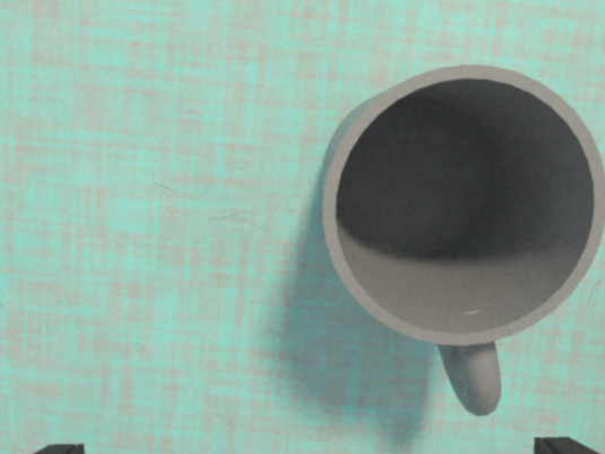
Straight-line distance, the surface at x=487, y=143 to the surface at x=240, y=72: 10 cm.
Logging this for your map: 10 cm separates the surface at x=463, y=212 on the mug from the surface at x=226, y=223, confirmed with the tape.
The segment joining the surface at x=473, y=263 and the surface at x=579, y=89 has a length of 9 cm.
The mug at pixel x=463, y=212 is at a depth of 25 cm.
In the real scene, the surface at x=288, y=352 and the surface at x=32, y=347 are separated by 12 cm, point to point.
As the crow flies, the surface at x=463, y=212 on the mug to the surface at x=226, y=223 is 10 cm.
